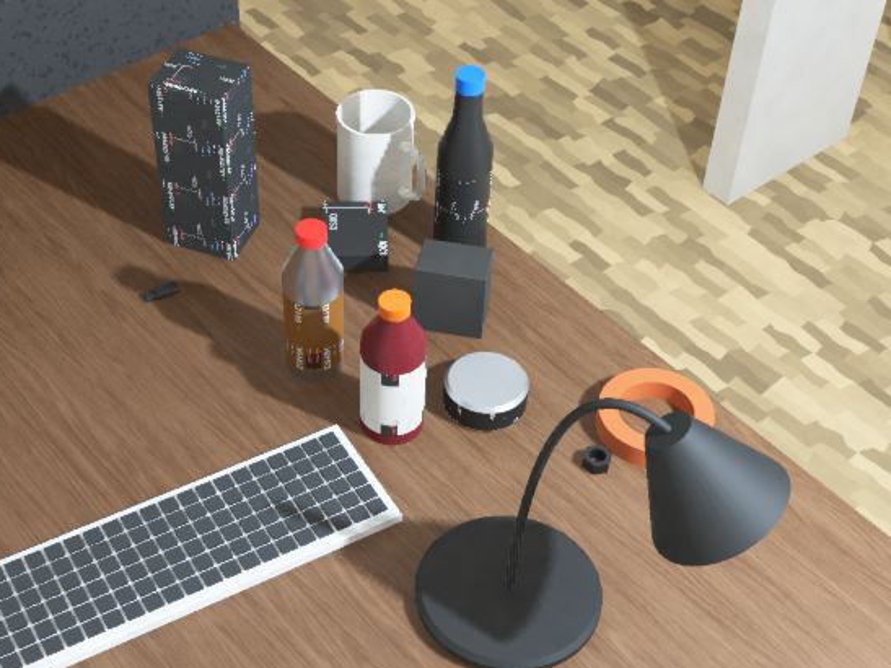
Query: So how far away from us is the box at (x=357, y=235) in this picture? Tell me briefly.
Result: 1.66 m or so.
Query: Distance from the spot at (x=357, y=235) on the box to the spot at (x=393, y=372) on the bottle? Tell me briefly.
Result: Roughly 0.3 m.
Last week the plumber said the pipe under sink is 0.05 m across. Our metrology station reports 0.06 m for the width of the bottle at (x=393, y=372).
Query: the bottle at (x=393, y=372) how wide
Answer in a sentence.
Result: No need to estimate: it's 0.06 m.
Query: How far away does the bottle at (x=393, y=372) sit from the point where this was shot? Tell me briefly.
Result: 1.37 m.
